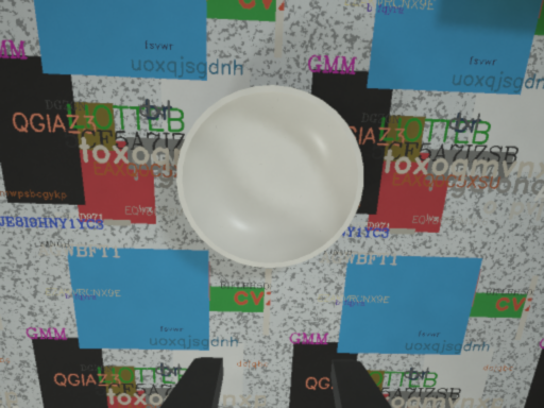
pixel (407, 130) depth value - 0.215 m
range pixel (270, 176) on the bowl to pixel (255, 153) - 0.016 m
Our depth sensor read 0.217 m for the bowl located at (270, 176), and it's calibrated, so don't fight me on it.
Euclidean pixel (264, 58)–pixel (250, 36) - 0.013 m
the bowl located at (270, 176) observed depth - 0.217 m
